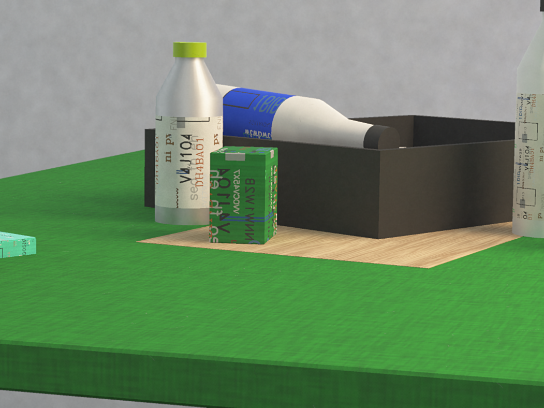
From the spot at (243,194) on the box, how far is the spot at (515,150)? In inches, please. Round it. 10 inches
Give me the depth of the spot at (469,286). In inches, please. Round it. 46 inches
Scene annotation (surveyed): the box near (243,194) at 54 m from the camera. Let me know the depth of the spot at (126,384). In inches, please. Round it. 37 inches
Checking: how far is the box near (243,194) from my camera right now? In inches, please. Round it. Roughly 54 inches. The 54 m figure must have the wrong number or unit.
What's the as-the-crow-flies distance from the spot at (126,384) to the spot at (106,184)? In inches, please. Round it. 35 inches
